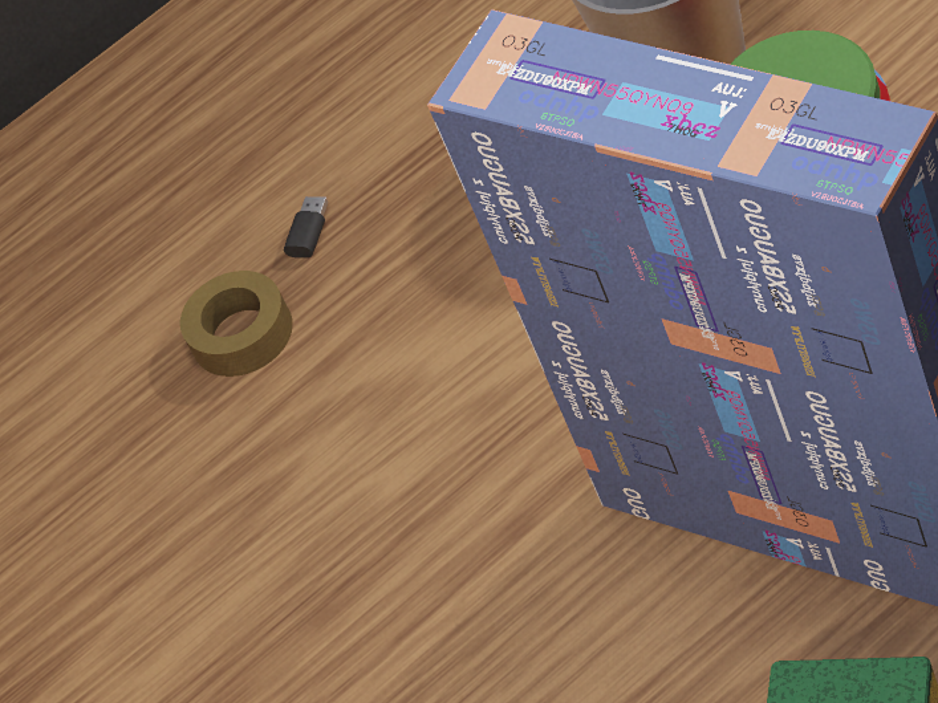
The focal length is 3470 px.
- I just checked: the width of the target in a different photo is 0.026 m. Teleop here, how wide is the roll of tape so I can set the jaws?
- 0.05 m
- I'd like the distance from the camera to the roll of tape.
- 1.76 m
